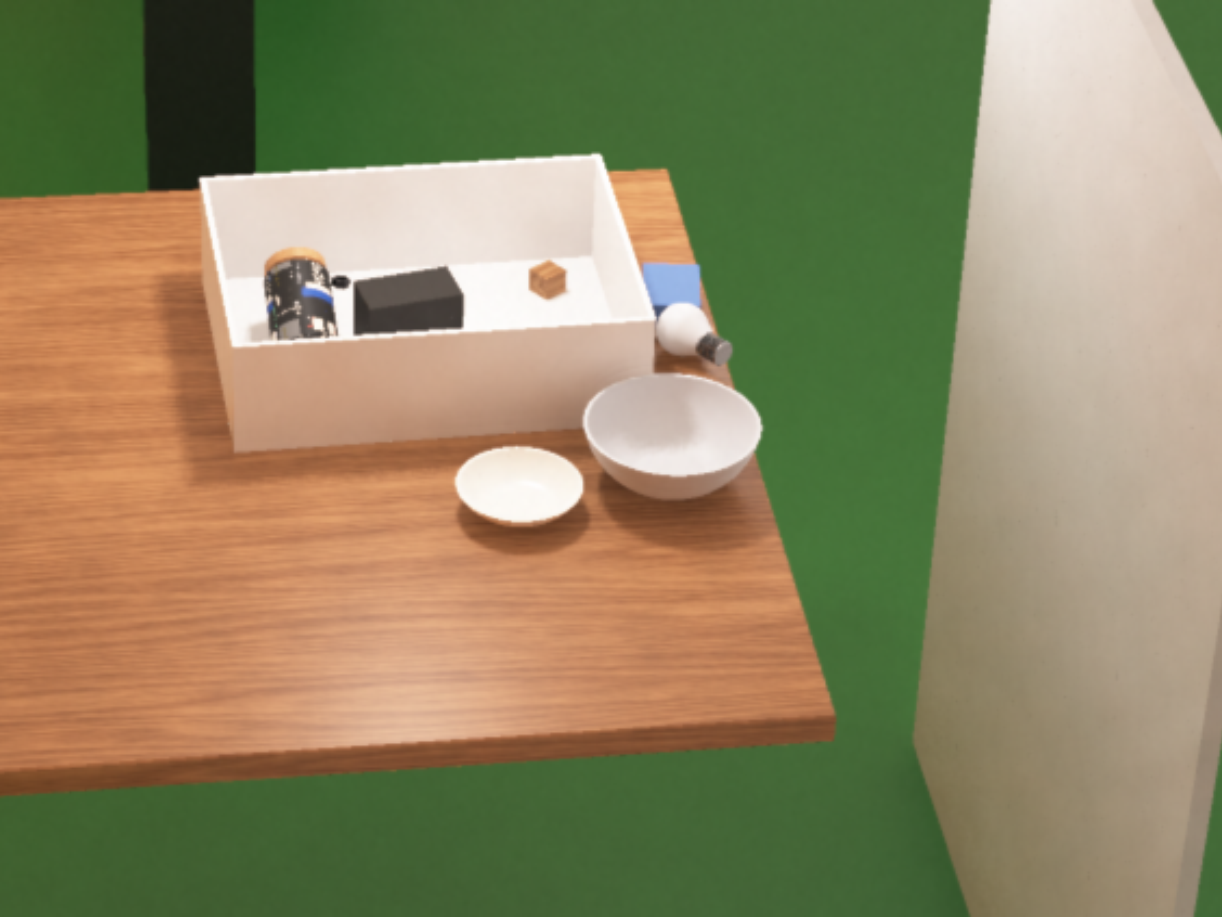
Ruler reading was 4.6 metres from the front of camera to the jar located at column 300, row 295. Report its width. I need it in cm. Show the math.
Distance = 460.0 cm (your figure)
Endpoints: (265, 298), (329, 290)
Size in pixels = √((329 - 265)² + (298 - 290)²) = 64 px
Focal length ≈ 4240 px
Physical size = distance · size in pixels / focal length = 460.0 · 64 / 4240 = 6.9 cm
